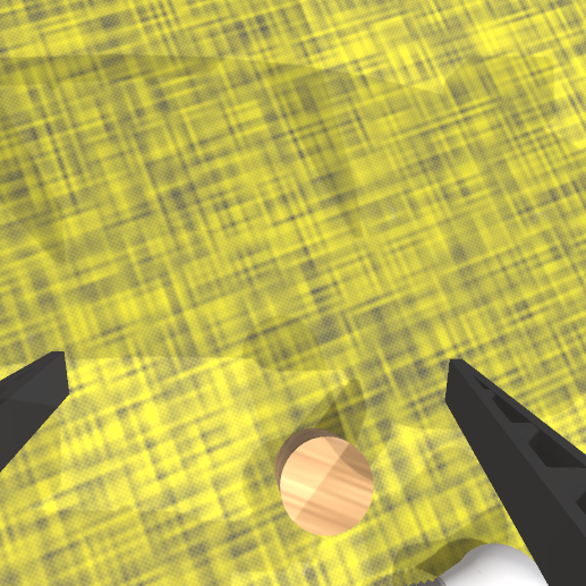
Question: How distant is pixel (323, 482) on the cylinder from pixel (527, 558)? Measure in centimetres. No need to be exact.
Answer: Around 7 cm, point to point.

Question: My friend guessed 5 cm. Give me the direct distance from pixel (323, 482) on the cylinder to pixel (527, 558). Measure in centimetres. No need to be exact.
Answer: Just about 7 cm.

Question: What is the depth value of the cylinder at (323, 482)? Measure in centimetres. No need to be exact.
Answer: Roughly 15 cm.

